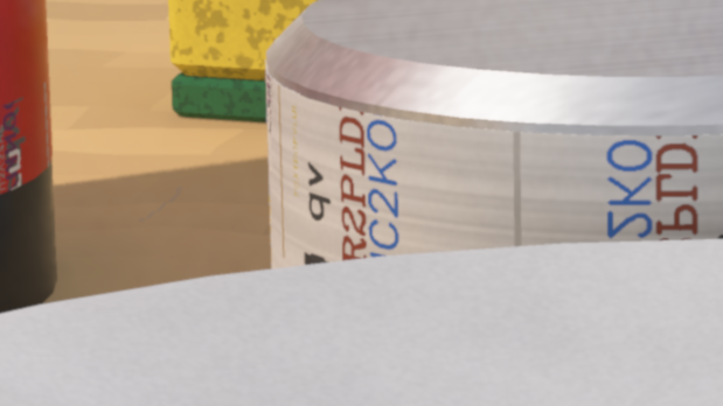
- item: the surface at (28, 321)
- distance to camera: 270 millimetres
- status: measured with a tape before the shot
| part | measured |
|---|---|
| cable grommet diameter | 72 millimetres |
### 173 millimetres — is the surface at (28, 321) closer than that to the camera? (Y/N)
N

